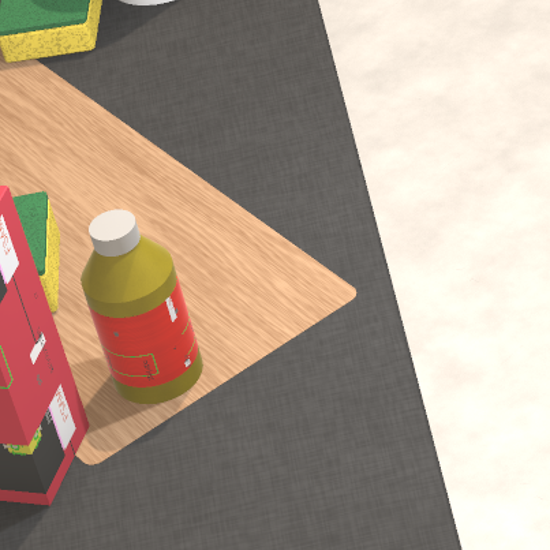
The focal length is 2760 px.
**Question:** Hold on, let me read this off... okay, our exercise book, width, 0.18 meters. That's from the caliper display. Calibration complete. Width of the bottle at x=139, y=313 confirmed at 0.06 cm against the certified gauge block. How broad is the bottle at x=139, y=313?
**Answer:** That 0.06 cm doesn't fit this picture. I'd estimate 0.06 meters.

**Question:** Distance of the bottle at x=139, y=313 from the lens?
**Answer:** 1.73 meters

